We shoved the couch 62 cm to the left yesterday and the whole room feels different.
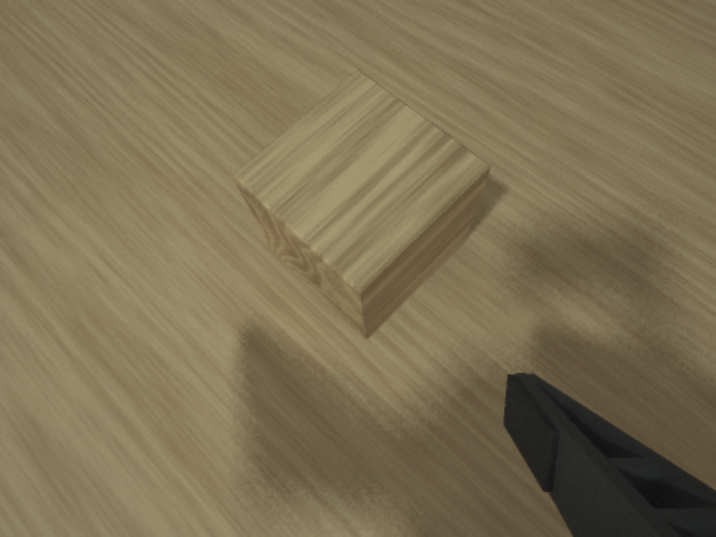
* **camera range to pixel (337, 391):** 18 cm.
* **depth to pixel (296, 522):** 16 cm.
